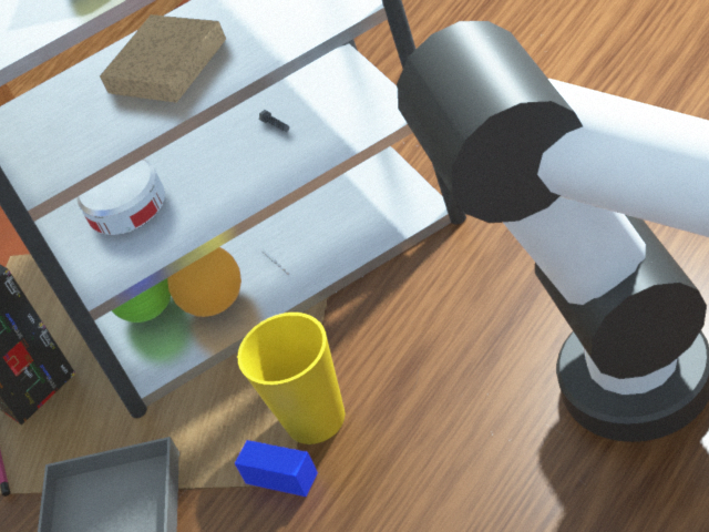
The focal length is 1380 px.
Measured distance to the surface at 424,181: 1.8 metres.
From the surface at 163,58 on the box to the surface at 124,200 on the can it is 0.186 metres.
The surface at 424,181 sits 1.8 metres from the camera.
